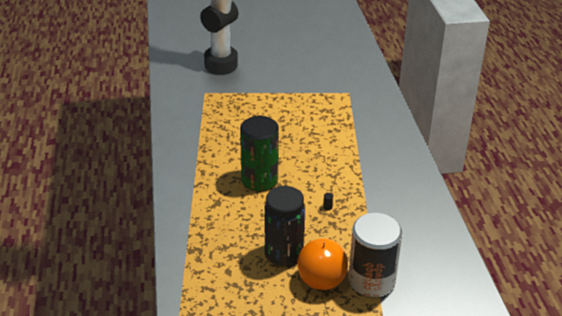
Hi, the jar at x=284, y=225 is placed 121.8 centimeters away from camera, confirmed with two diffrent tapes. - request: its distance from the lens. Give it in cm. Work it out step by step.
Distance from the camera ≈ 121.8 cm (given)
No estimate is needed, so the answer is 121.8 cm.
